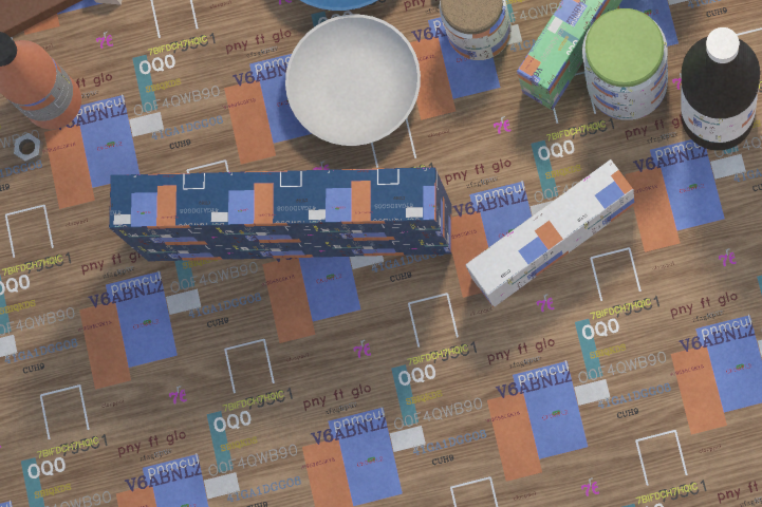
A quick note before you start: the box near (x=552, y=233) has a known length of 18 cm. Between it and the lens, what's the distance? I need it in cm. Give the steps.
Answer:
Actual size ≈ 18.0 cm (your figure)
Opposite edges: (478, 287), (626, 179)
Size in the image = sqrt((626 - 478)^2 + (287 - 179)^2) = 183 px
Focal length ≈ 2640 px
Distance = focal length * actual size / size in the image = 2640 * 18.0 / 183 = 259.7 cm
